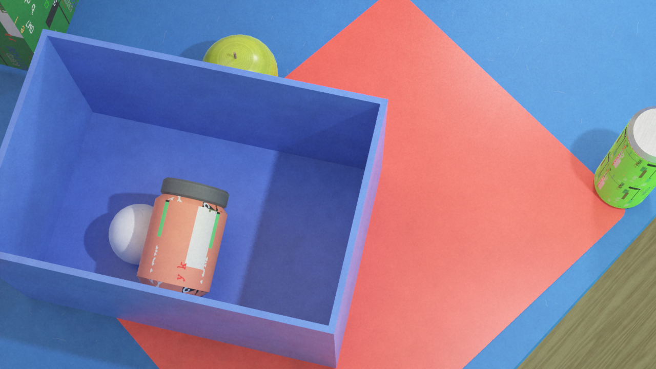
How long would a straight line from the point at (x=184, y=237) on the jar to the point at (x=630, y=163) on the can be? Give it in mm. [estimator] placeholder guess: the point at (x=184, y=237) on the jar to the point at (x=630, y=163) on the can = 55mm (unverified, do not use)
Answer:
Close to 392mm.
